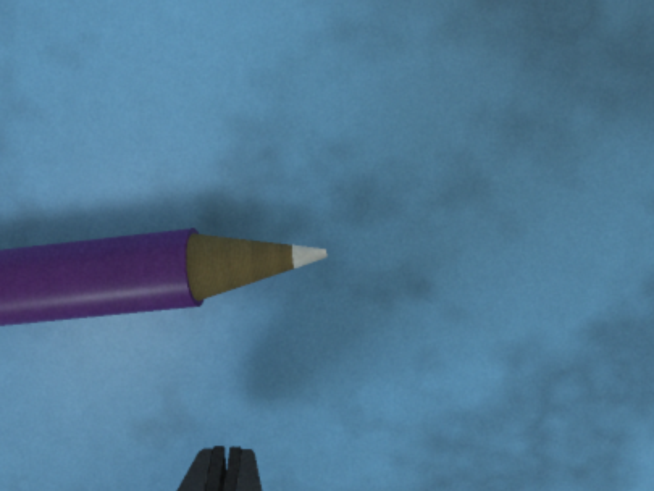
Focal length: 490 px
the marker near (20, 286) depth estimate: 71mm.
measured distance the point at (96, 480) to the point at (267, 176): 76mm.
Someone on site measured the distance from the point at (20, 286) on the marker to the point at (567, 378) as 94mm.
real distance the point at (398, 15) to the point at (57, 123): 54mm.
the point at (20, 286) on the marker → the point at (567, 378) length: 94mm.
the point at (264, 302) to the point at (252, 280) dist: 13mm.
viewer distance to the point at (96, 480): 104mm.
